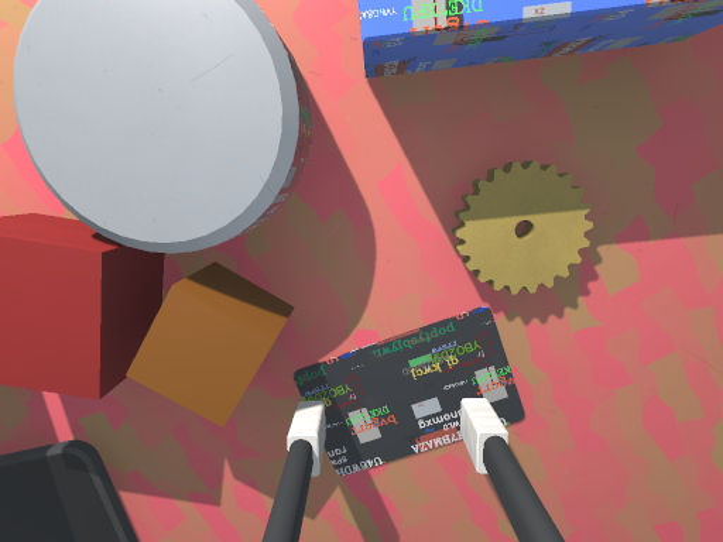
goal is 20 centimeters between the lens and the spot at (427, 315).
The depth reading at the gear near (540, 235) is 14.9 centimeters.
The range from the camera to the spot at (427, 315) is 16.7 centimeters.
